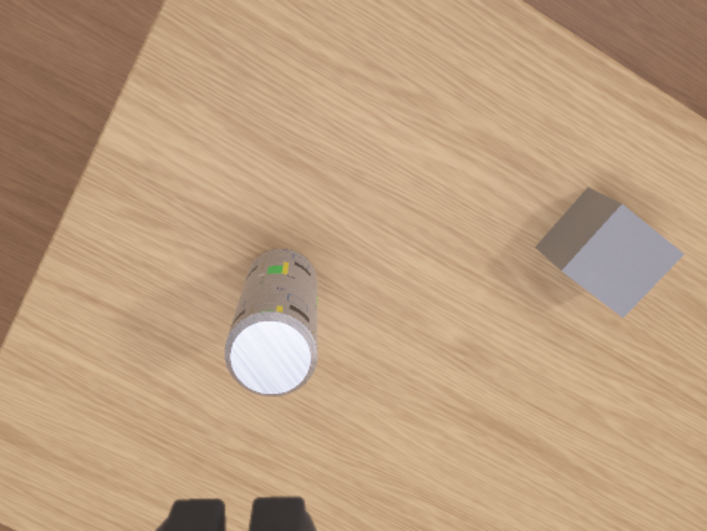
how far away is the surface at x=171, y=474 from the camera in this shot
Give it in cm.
About 54.4cm.
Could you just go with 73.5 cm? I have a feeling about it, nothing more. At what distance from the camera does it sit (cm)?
About 54.4cm.
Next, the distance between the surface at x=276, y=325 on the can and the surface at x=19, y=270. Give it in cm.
About 107.9cm.
